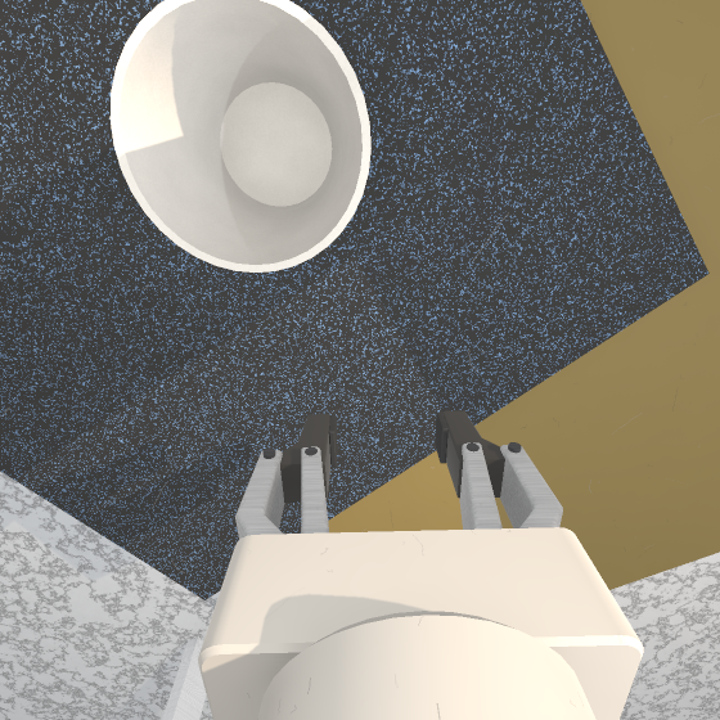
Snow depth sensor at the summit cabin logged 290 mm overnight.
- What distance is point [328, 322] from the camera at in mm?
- The depth at point [328, 322] is 258 mm.
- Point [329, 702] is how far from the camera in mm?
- The camera is separated from point [329, 702] by 65 mm.
